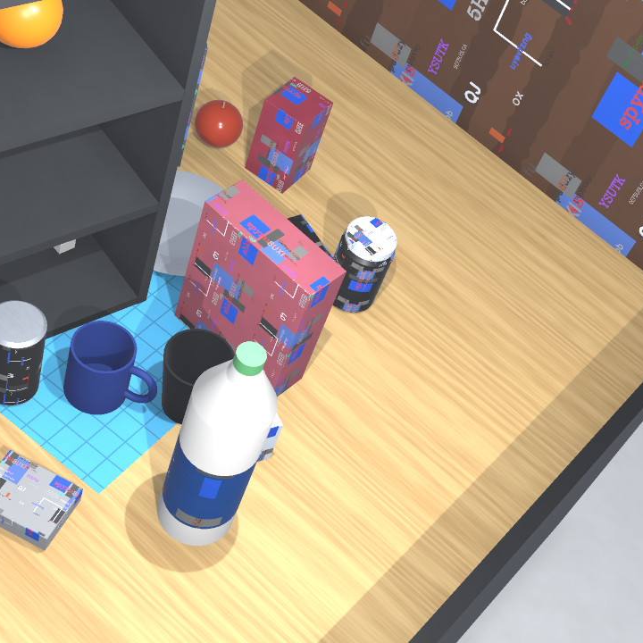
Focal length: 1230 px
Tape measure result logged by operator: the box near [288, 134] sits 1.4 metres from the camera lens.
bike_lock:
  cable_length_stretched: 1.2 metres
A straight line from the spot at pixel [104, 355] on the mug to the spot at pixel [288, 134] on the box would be 0.3 metres long.
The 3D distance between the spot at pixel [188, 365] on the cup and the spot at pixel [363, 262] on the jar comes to 0.2 metres.
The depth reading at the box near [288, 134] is 1.4 metres.
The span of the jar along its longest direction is 0.1 metres.
